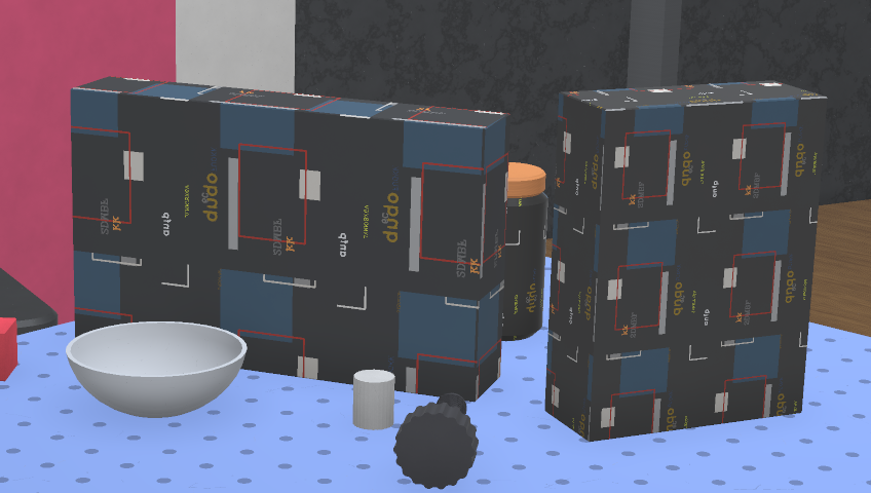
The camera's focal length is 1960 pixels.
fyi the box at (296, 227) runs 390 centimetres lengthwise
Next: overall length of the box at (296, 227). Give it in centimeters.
I think there's been a mix-up: it looks like 30.4 centimetres, not 390 centimetres.
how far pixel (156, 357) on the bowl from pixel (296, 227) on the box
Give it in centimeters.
About 12.9 centimetres
